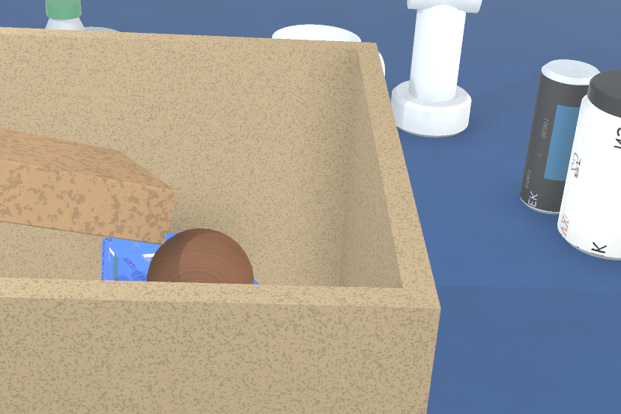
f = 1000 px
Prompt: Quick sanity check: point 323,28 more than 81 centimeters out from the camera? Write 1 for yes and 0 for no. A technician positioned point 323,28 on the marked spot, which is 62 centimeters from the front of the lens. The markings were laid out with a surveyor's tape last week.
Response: 0

